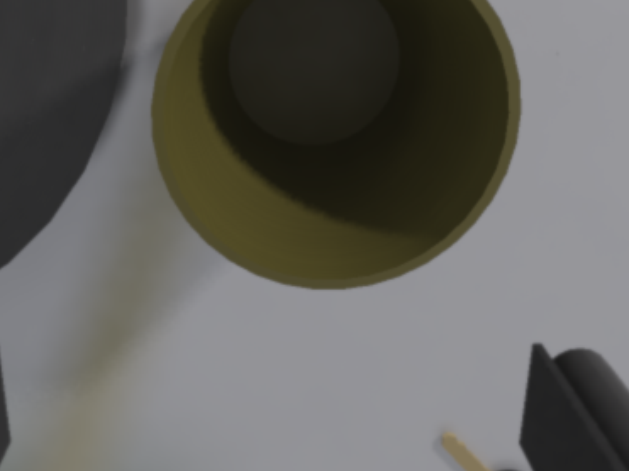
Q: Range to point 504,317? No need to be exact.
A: 0.32 m
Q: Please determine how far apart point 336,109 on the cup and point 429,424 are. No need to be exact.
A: 0.14 m
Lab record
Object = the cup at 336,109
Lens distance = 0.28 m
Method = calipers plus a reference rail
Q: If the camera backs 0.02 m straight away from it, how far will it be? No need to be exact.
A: 0.3 m
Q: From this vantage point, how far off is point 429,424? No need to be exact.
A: 0.34 m
